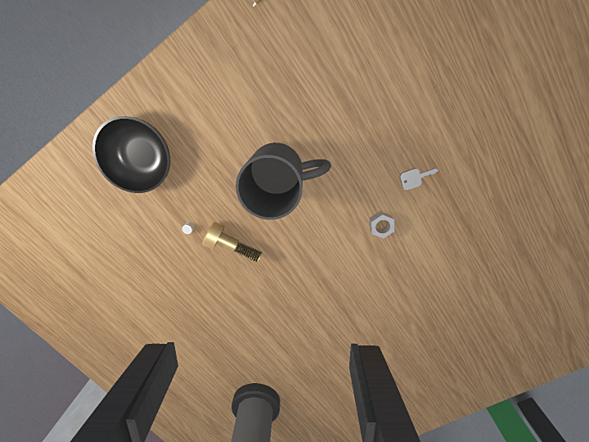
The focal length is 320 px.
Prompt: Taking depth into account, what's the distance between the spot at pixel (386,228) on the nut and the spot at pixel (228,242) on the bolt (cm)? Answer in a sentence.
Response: The straight-line distance between the spot at pixel (386,228) on the nut and the spot at pixel (228,242) on the bolt is 23 cm.

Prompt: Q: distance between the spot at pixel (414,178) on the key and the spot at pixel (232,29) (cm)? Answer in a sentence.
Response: As the crow flies, the spot at pixel (414,178) on the key to the spot at pixel (232,29) is 30.2 cm.

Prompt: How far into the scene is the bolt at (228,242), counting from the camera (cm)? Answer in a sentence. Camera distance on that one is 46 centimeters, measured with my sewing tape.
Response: The distance between the lens and the bolt at (228,242) is 46 cm.

